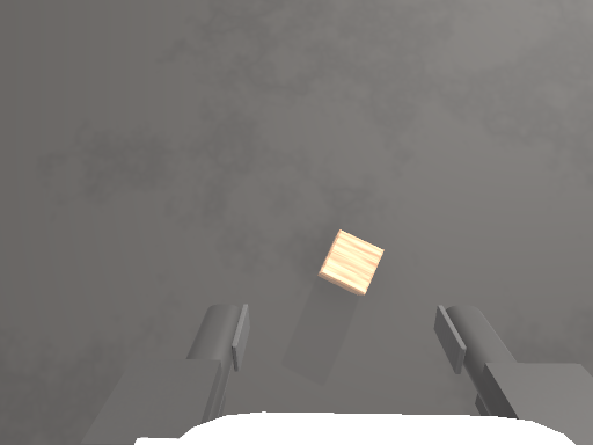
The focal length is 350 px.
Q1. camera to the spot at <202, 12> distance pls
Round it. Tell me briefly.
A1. It's about 0.26 m away.

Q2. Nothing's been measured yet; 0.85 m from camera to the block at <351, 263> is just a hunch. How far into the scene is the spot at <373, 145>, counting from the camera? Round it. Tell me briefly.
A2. I'd say 0.23 m.

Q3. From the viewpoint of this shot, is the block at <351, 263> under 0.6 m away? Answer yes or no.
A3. yes

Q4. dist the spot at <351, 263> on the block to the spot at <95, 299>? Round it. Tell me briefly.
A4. Around 0.16 m, point to point.

